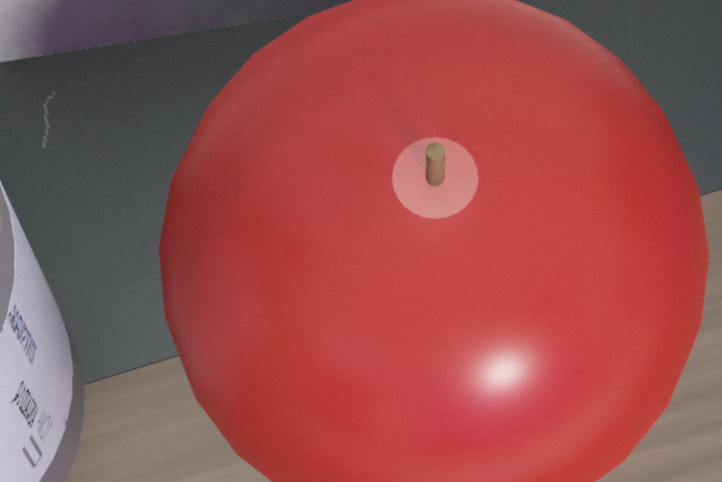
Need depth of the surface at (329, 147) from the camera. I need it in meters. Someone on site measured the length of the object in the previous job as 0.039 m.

0.346 m.

